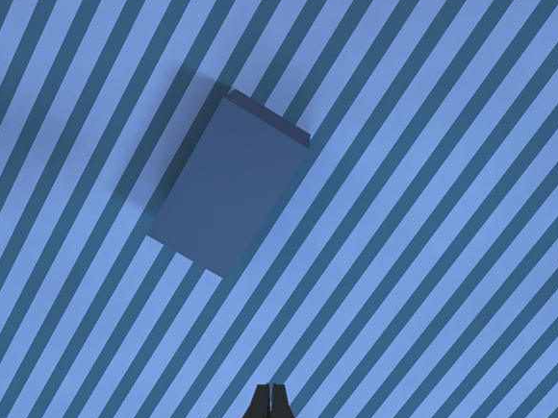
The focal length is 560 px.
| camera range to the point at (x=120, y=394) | 12.6 in |
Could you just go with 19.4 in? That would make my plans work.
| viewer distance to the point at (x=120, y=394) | 12.6 in |
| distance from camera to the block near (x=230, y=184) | 9.5 in |
